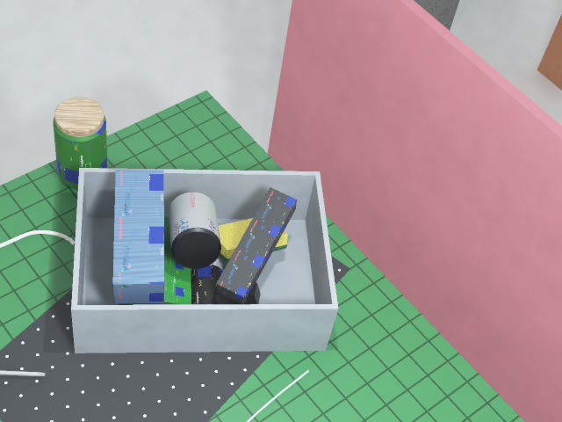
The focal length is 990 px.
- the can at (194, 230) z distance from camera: 1.4 m
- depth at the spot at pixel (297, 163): 2.1 m
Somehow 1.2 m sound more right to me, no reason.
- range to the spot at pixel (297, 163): 2.1 m
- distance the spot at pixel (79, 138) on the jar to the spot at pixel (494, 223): 0.7 m
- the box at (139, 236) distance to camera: 1.4 m
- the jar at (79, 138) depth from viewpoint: 1.6 m
